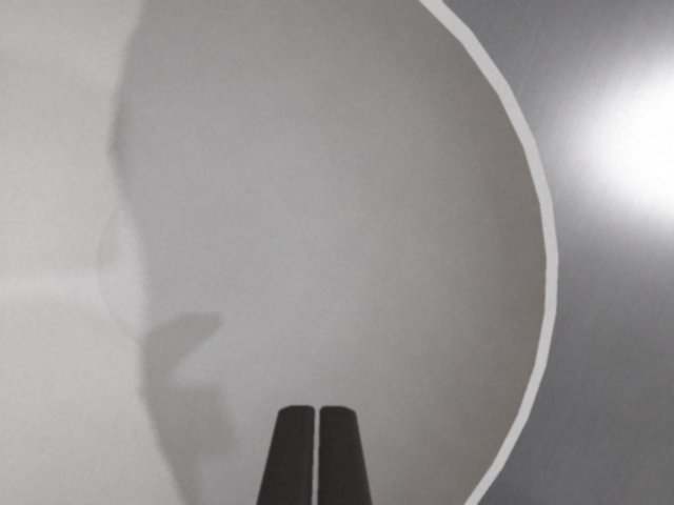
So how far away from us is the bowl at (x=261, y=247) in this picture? Roughly 15 cm.
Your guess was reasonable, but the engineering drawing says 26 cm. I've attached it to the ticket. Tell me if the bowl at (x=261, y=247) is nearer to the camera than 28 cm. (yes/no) Yes.
